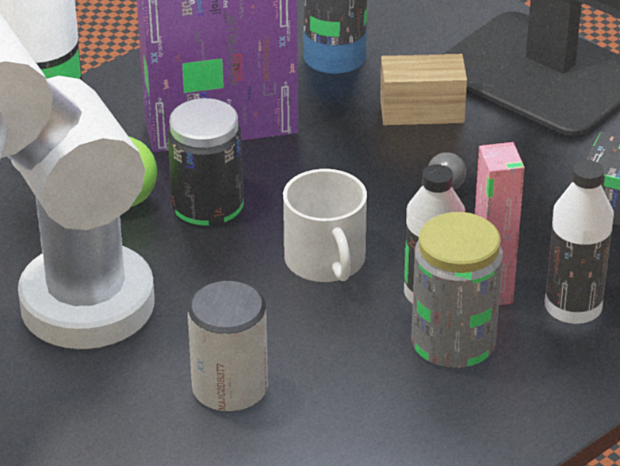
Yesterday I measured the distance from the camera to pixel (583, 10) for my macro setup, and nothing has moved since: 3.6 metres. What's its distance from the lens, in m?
3.6 metres
